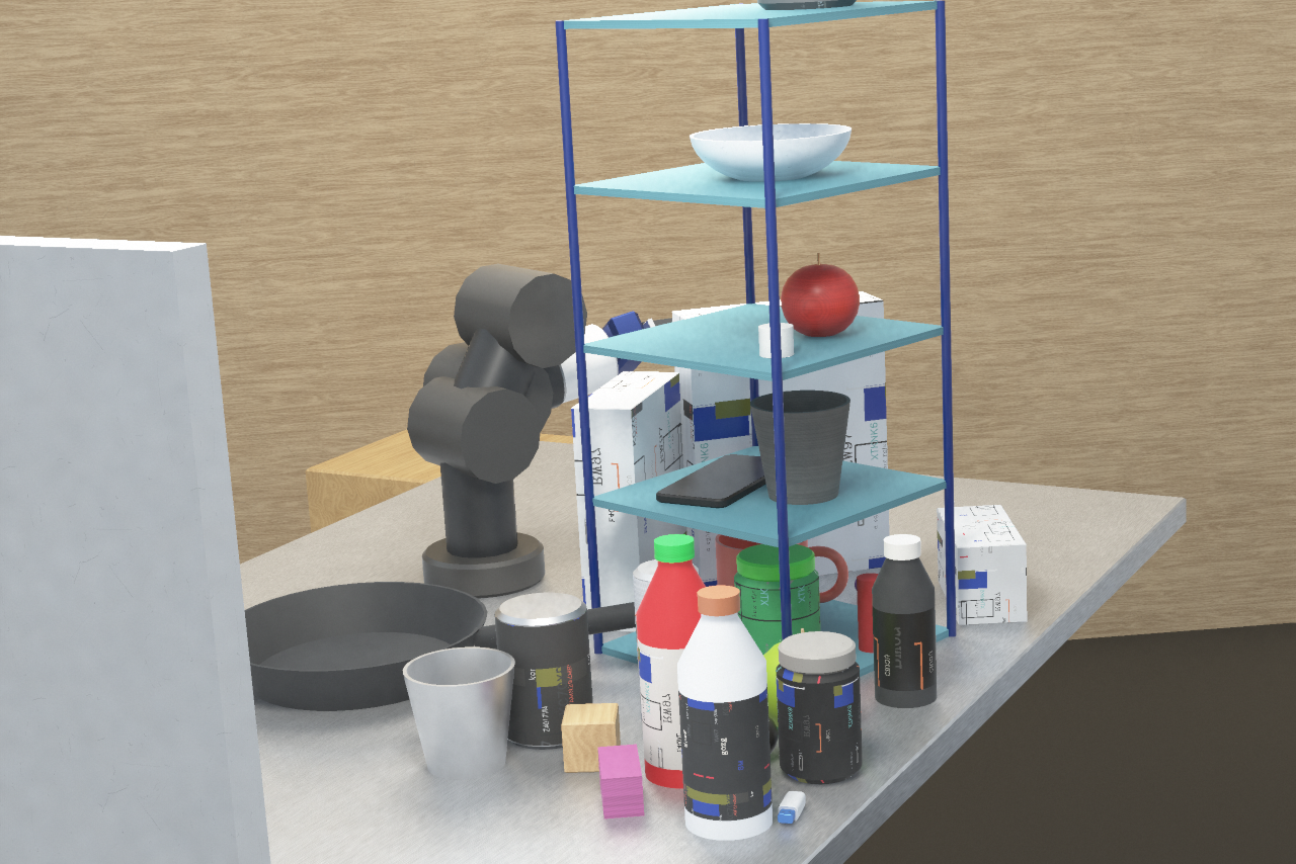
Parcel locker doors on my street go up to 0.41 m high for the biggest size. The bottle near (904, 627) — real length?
0.14 m
